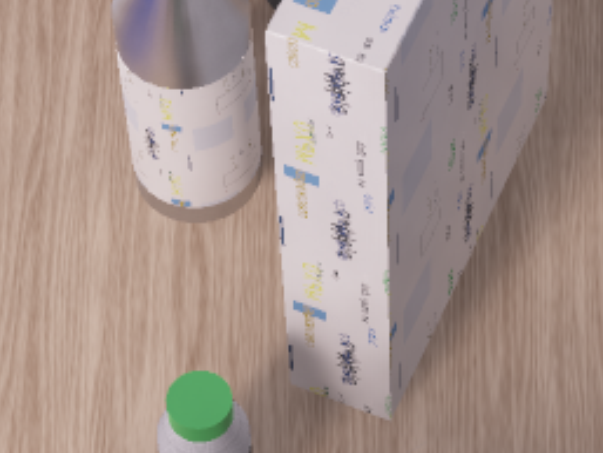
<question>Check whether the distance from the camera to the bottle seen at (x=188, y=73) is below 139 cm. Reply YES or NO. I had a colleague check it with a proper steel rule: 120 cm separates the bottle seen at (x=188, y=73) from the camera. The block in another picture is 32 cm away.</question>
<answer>YES</answer>
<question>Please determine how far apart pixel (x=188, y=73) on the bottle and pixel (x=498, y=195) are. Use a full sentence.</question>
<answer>The segment joining pixel (x=188, y=73) on the bottle and pixel (x=498, y=195) has a length of 16 cm.</answer>
